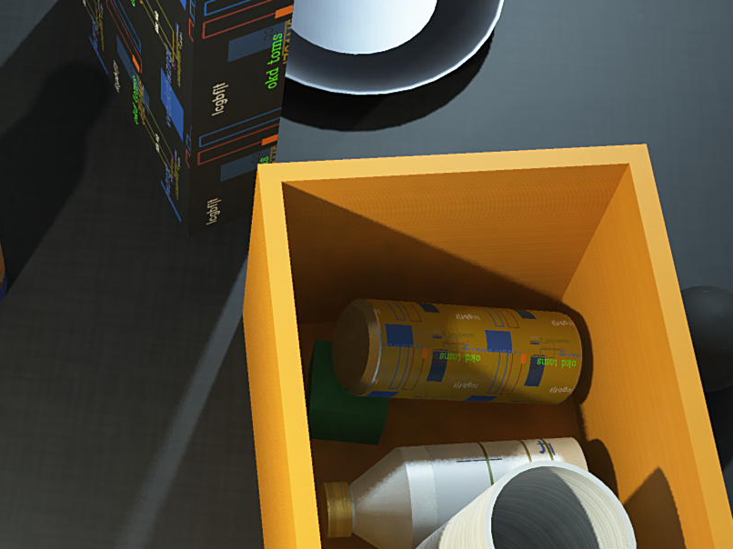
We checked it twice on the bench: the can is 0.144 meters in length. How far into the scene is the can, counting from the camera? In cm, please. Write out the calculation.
Actual size ≈ 14.4 cm (from the question)
Opposite edges: (332, 345), (583, 359)
Apparent size = √((583 − 332)² + (359 − 345)²) = 251 px
Focal length ≈ 1590 px
Depth = focal length × actual size / apparent size = 1590 × 14.4 / 251 = 91.2 cm
